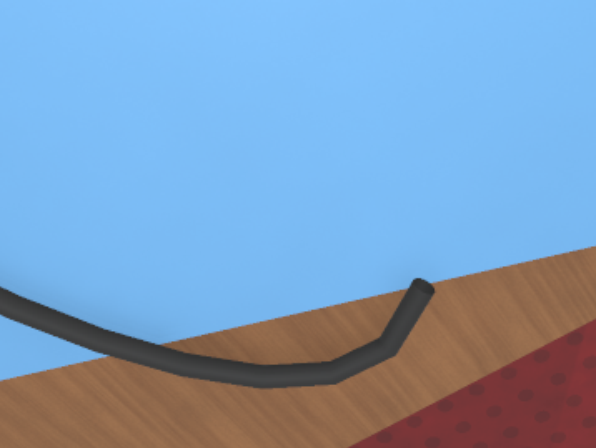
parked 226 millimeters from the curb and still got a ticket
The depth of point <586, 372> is 1380 millimeters.
